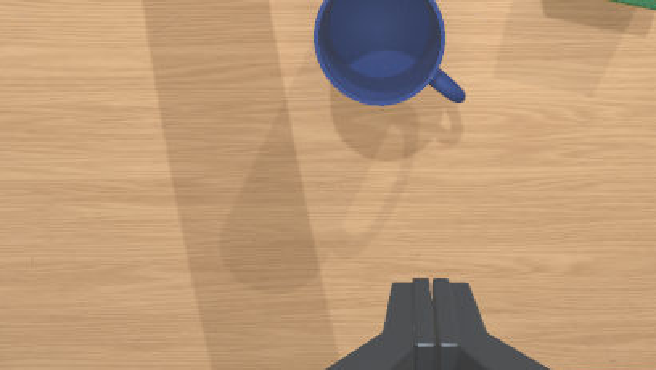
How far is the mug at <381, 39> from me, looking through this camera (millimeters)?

480

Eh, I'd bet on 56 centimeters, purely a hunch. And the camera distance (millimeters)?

480

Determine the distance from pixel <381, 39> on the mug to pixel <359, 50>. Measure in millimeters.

21

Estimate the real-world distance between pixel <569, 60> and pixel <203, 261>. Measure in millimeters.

383

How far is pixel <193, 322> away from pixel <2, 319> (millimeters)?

188

